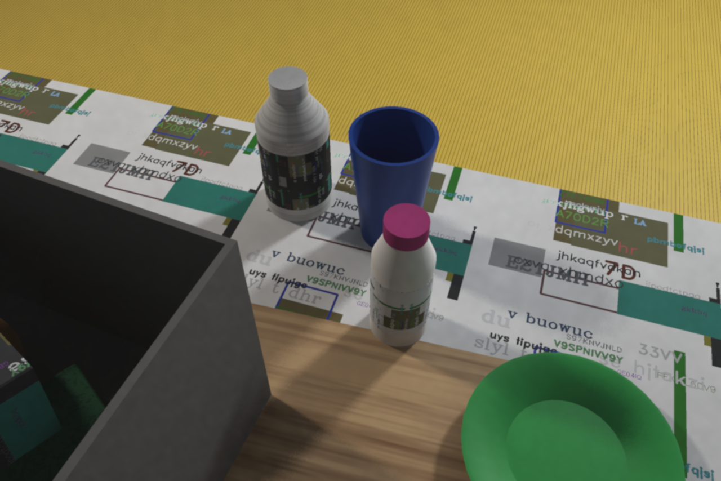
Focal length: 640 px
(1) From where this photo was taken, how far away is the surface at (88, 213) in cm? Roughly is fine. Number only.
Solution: 36
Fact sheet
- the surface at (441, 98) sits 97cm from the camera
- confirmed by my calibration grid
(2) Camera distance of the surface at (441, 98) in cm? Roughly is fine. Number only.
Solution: 97
